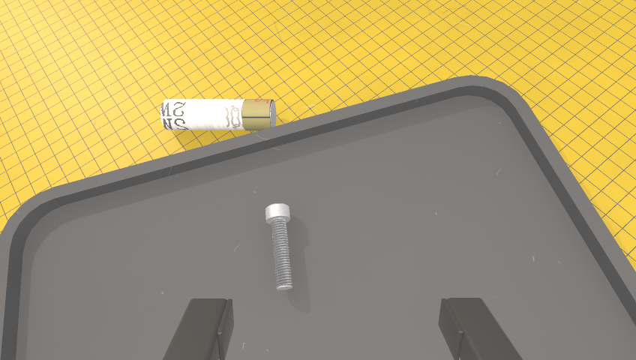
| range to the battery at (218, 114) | 22.3 cm |
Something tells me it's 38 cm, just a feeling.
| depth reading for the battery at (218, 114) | 22.3 cm |
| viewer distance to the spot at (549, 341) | 17.3 cm |
